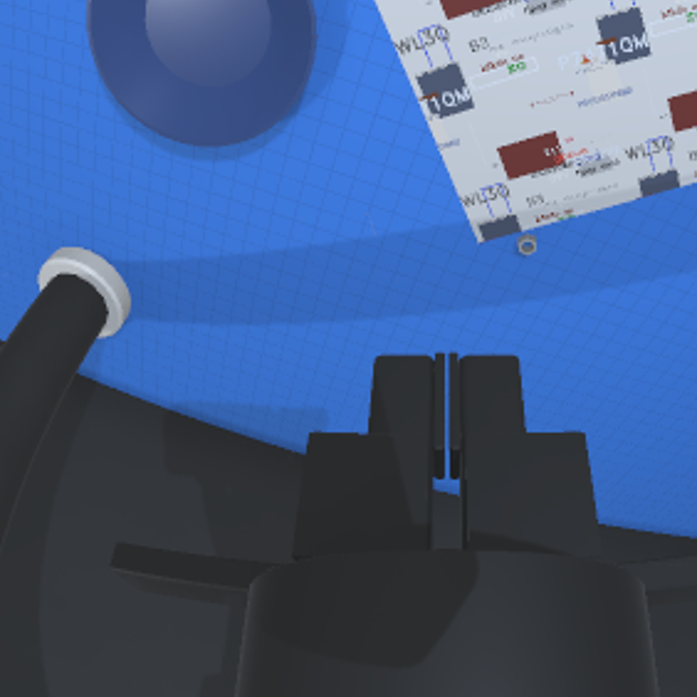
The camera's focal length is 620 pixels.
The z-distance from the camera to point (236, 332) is 53.7 cm.
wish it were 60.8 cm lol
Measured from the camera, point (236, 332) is 53.7 cm away.
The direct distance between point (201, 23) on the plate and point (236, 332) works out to 26.7 cm.
